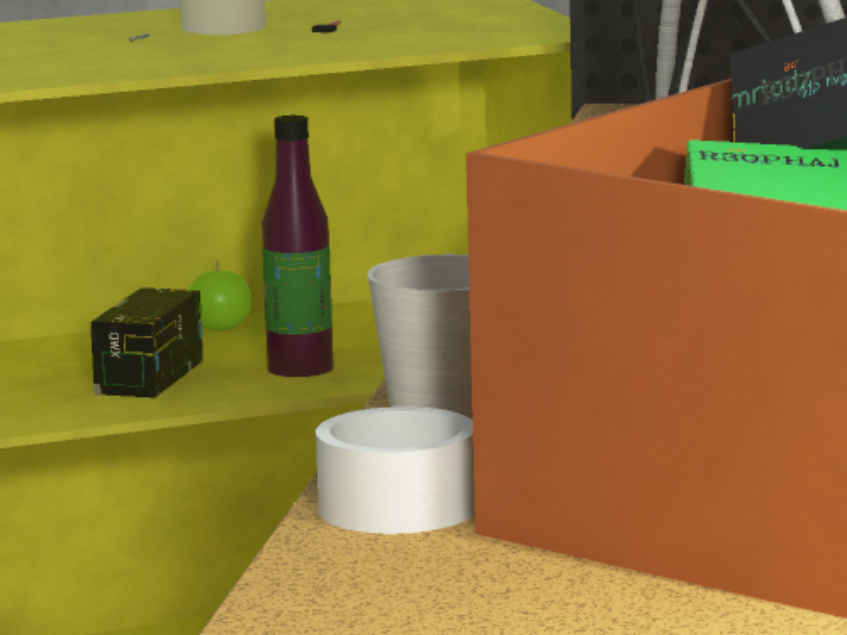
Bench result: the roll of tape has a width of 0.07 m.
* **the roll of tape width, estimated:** 0.07 m
